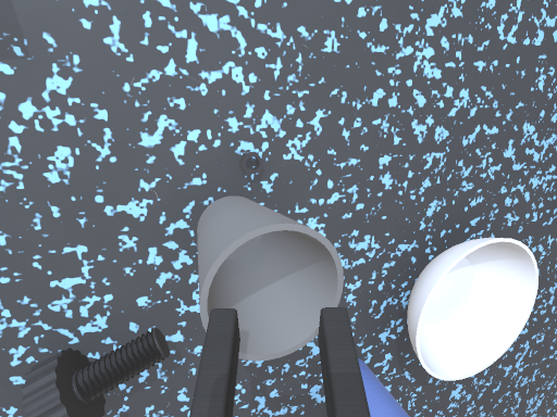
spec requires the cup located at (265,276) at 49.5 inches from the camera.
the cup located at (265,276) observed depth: 8.1 inches.
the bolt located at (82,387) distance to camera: 7.4 inches.
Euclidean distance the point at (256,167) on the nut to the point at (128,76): 3.4 inches.
